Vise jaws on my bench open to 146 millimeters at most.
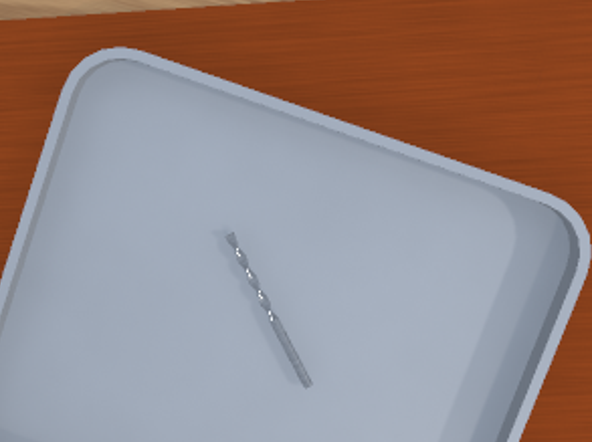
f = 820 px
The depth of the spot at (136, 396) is 288 millimeters.
